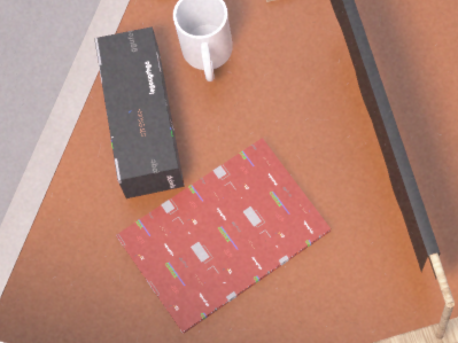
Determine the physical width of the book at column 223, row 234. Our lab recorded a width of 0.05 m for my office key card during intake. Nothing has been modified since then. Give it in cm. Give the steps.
Distance from the camera ≈ 161.2 cm
Opposite edges: (190, 184), (257, 281)
Span in pixels = √((257 - 190)² + (281 - 184)²) = 118 px
Focal length ≈ 1290 px
True span = distance from the camera × span in pixels / focal length = 161.2 × 118 / 1290 = 14.7 cm
